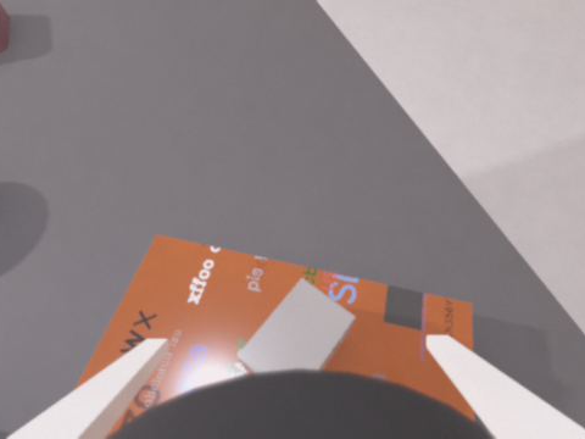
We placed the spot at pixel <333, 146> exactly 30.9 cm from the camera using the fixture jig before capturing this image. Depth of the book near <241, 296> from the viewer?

21.3 cm.

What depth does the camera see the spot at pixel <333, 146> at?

30.9 cm.

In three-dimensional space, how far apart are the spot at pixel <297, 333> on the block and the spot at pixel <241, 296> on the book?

5.6 cm.

